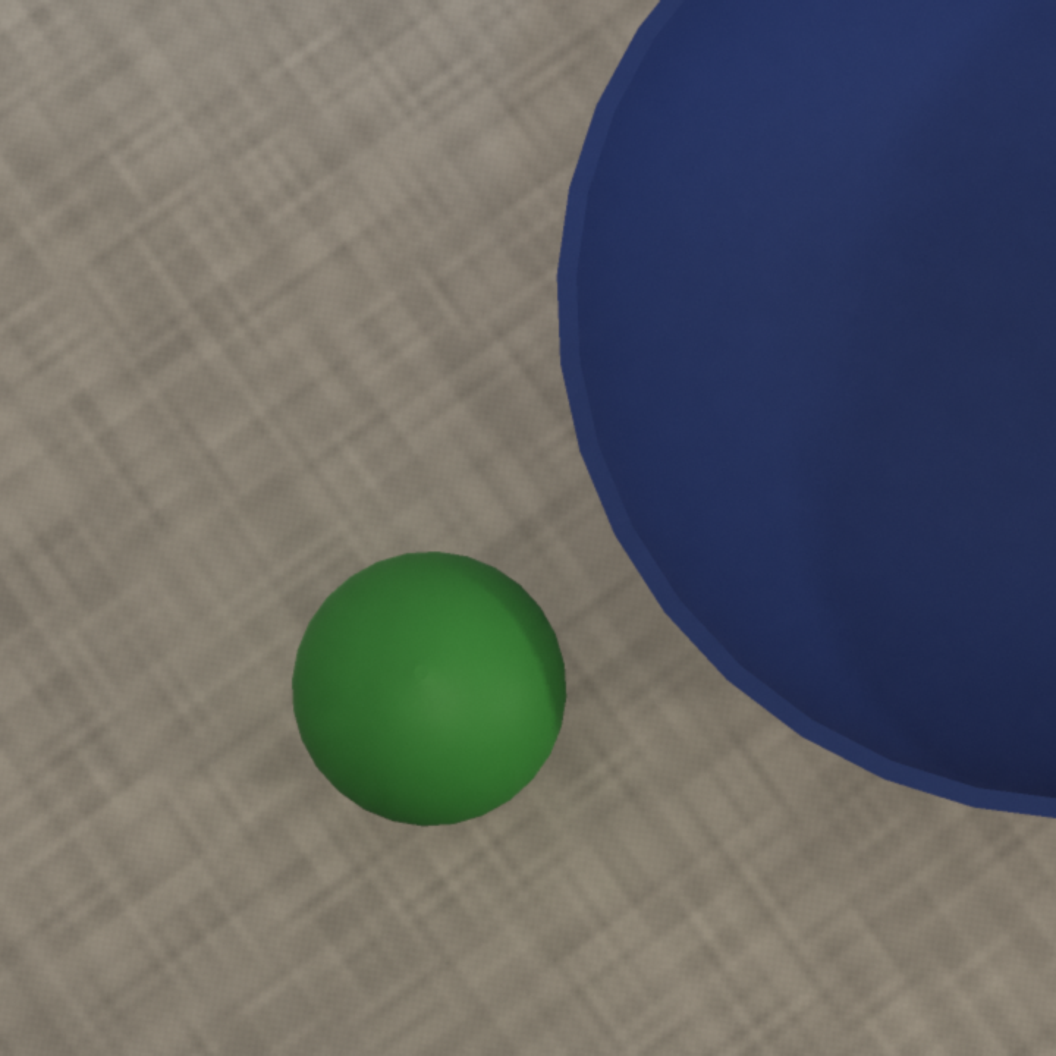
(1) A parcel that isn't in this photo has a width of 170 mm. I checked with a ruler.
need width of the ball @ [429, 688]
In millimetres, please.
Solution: 42 mm
